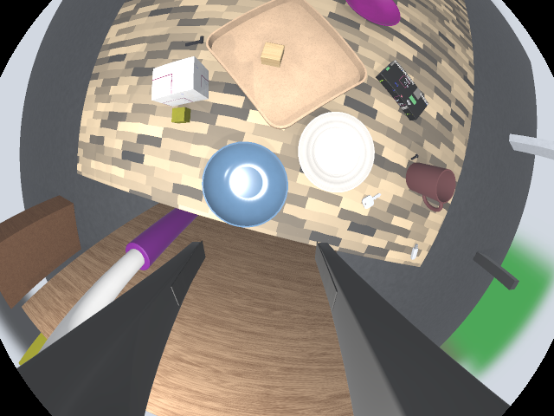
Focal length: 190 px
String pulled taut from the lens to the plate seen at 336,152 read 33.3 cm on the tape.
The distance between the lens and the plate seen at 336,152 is 33.3 cm.
